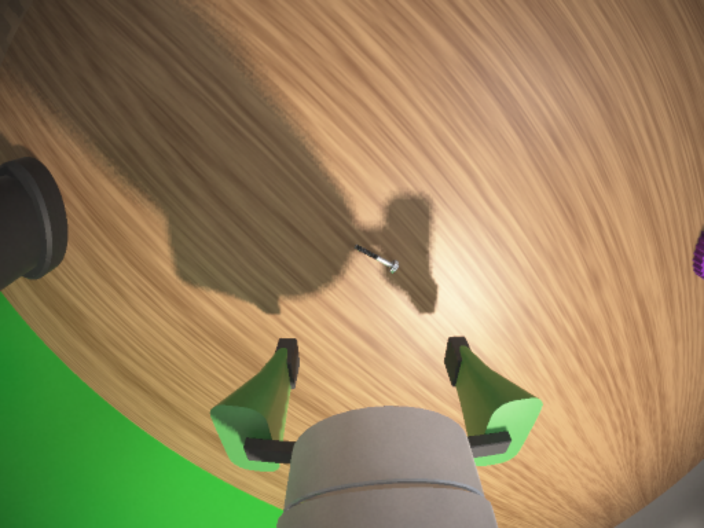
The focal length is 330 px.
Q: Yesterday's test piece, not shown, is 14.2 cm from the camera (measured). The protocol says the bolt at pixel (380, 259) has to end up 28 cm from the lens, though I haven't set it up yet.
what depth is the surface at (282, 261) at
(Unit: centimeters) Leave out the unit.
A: 18
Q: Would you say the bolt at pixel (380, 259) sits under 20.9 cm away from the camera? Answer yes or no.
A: yes
